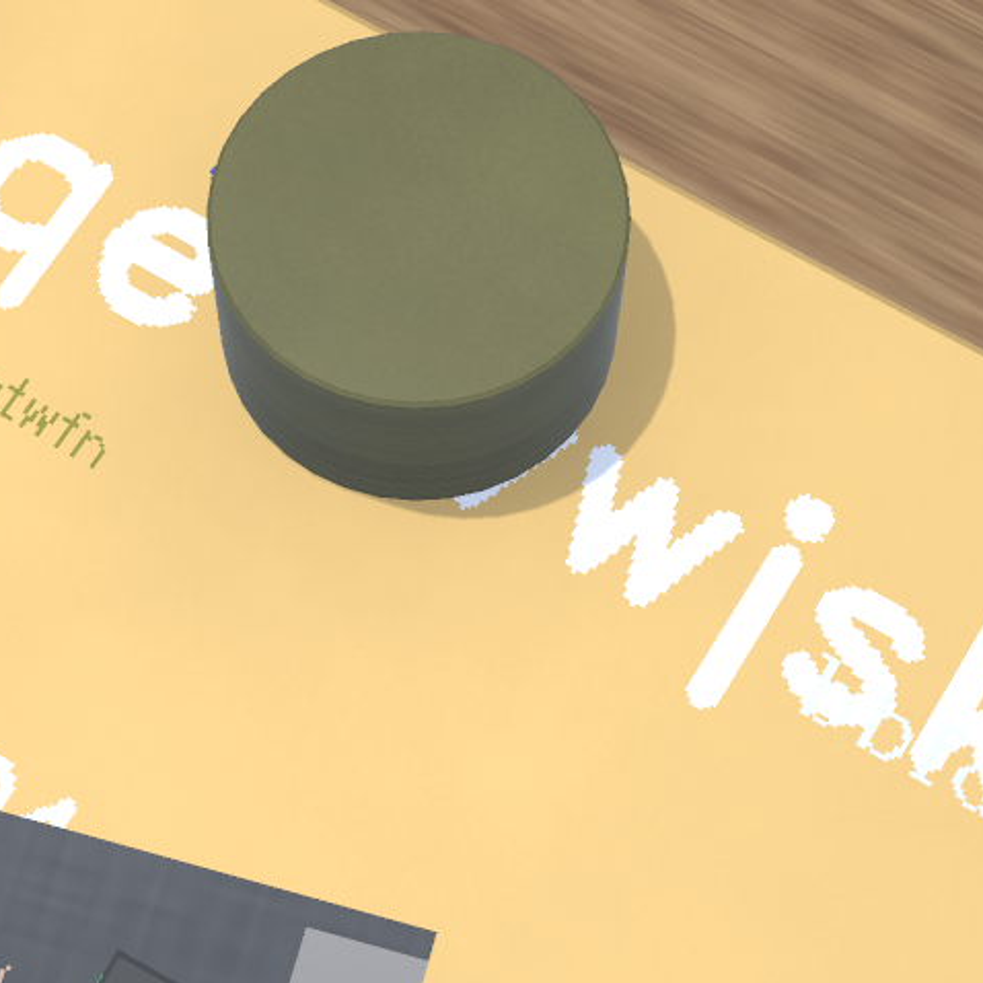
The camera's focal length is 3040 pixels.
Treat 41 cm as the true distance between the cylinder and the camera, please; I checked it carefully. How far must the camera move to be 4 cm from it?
It works out to 37 cm.

